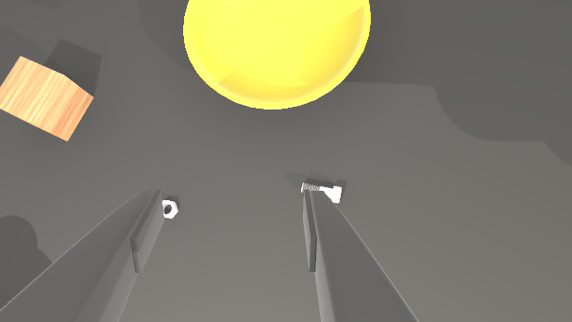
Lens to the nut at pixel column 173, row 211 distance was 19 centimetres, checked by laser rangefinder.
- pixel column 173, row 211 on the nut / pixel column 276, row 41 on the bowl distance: 9.3 centimetres
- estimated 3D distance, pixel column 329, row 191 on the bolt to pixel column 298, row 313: 5.2 centimetres
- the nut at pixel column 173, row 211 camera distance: 19 centimetres
